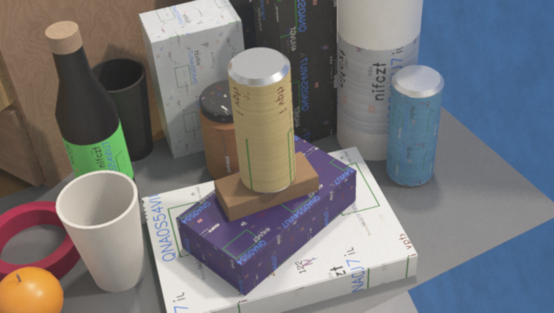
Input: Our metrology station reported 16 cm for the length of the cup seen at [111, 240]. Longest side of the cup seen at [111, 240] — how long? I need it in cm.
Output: 16 cm.
